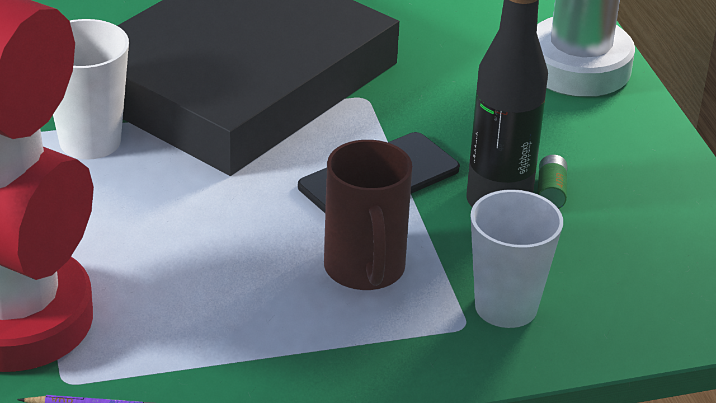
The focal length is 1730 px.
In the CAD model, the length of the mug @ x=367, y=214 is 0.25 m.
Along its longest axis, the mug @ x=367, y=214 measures 0.25 m.
